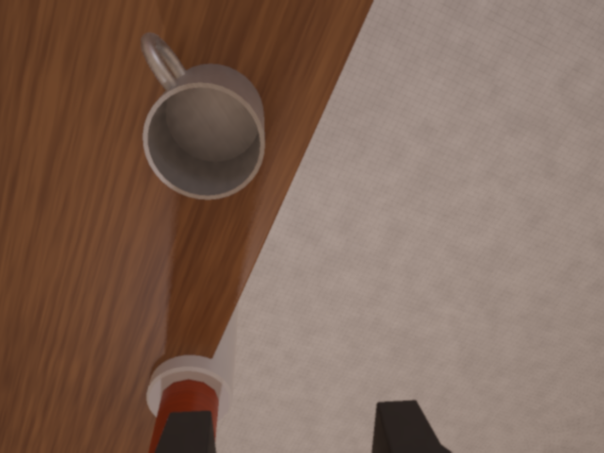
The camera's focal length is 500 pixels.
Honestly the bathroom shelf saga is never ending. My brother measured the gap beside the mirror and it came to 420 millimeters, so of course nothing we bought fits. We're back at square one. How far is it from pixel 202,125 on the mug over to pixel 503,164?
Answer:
approx. 1091 millimeters
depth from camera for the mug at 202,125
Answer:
approx. 406 millimeters
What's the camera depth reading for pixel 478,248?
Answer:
approx. 1421 millimeters
